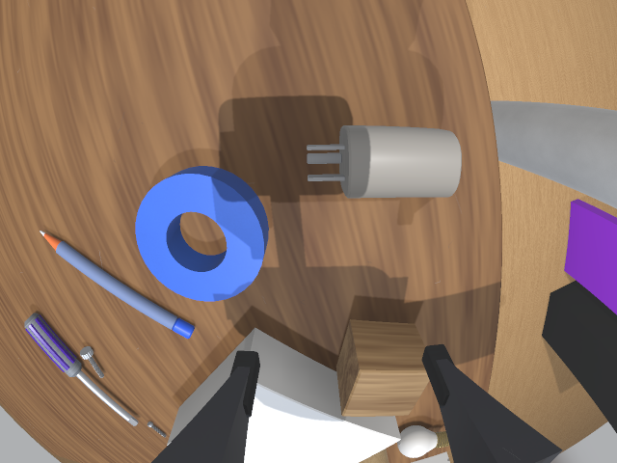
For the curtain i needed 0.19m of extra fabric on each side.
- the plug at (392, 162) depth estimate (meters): 0.108
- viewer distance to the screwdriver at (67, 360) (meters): 0.19
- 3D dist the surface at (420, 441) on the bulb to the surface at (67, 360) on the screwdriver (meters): 0.316
